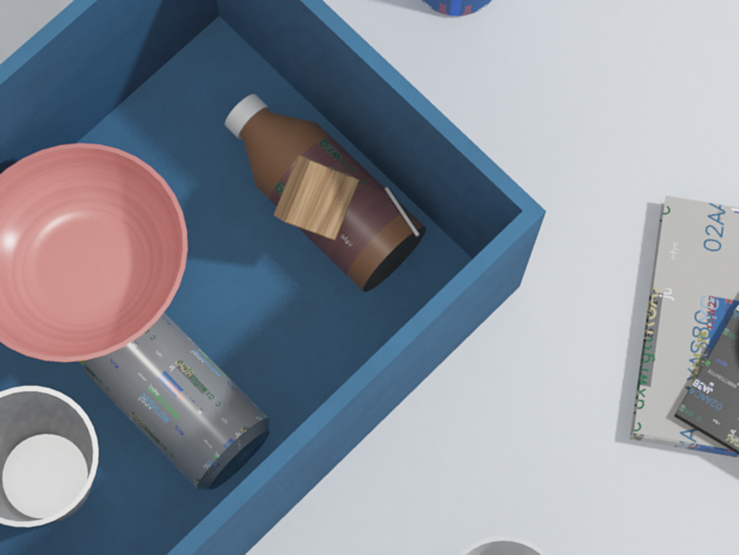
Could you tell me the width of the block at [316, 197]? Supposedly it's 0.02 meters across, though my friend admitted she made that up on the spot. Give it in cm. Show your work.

Distance ≈ 121.6 cm
Endpoints: (286, 185), (346, 210)
Apparent size = √((346 - 286)² + (210 - 185)²) = 65 px
Focal length ≈ 1860 px
Actual size = distance × apparent size / focal length = 121.6 × 65 / 1860 = 4.2 cm
